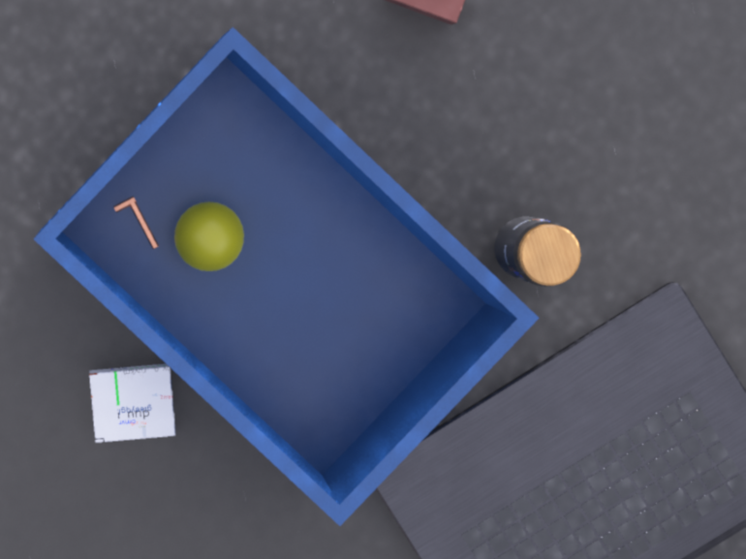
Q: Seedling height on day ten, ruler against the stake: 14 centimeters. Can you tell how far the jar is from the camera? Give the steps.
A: Actual size ≈ 5.8 cm
Edges: (527, 281), (547, 221)
Size in the image = √((547 - 527)² + (281 - 221)²) = 63 px
Focal length ≈ 2150 px
Distance = focal length × actual size / size in the image = 2150 × 5.8 / 63 = 197.9 cm
